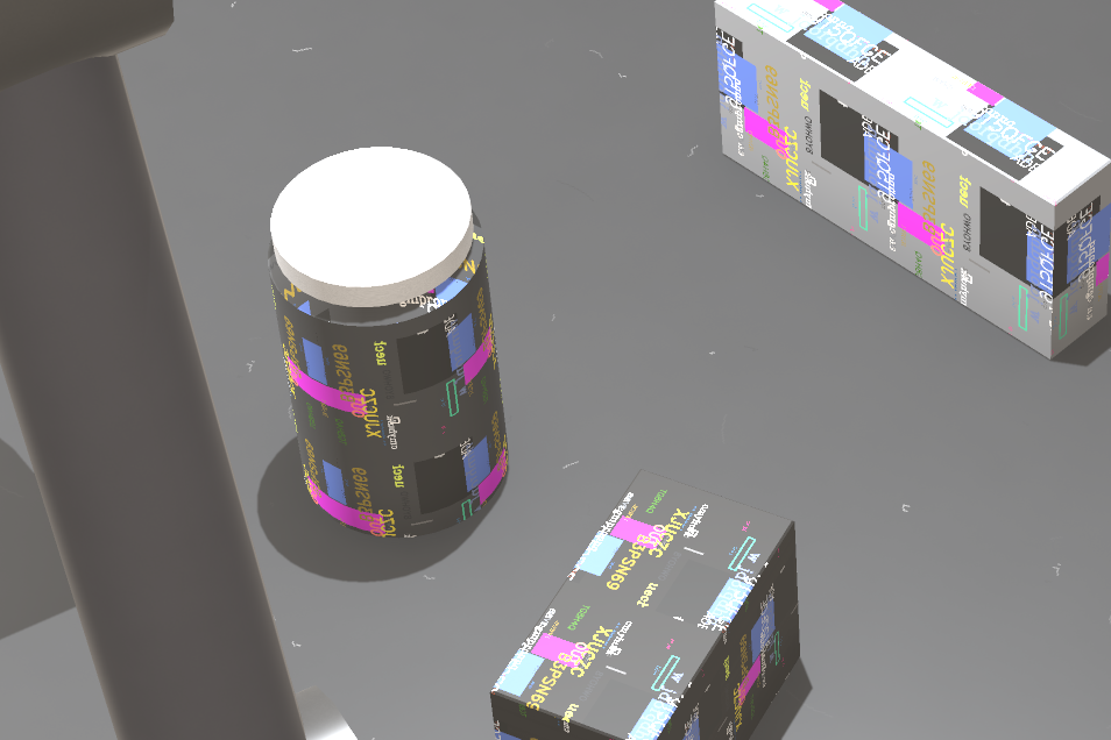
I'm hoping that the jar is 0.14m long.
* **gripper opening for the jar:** 0.08m
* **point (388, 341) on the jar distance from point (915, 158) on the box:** 0.26m
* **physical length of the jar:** 0.16m
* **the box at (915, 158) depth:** 1.63m
